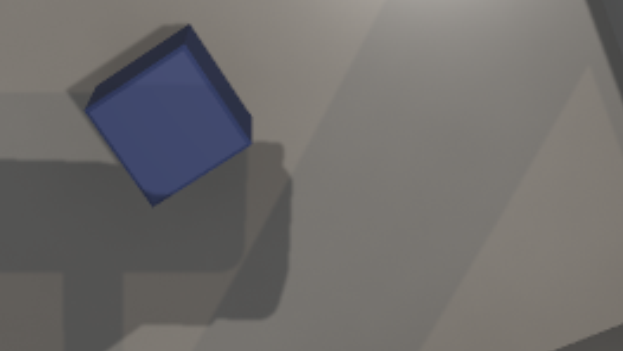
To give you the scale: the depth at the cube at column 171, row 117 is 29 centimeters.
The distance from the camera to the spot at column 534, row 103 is 32.1 centimeters.
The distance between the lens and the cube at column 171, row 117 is 29 centimeters.
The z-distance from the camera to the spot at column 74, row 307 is 33.1 centimeters.
